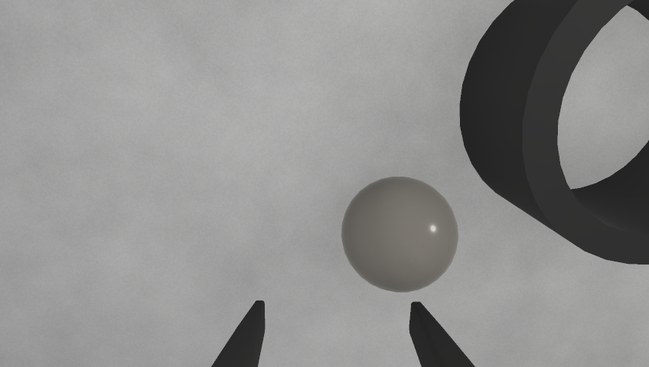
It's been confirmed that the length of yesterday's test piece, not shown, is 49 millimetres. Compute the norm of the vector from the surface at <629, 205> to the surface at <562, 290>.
56 millimetres

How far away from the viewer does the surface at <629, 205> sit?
152 millimetres

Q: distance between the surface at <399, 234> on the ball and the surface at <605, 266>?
121 millimetres

